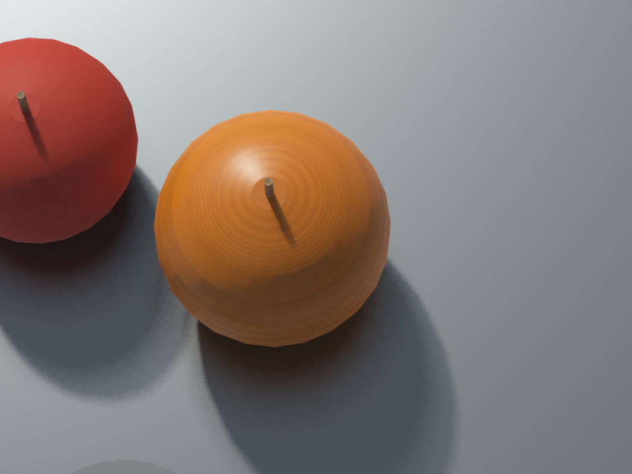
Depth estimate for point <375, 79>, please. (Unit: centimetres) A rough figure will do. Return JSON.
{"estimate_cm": 89}
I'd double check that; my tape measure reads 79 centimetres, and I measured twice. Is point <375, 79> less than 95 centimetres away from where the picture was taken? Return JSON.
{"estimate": true}
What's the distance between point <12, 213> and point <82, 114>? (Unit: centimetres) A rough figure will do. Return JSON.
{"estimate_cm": 3}
